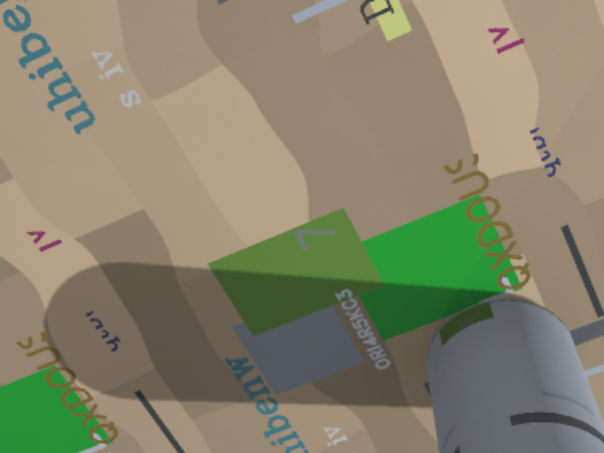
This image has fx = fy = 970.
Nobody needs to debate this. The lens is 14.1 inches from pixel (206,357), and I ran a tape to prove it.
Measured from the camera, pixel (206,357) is 14.1 inches away.
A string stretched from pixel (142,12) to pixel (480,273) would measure 5.7 inches.
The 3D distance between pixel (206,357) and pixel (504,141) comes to 5.3 inches.
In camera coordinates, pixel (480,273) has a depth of 13.3 inches.
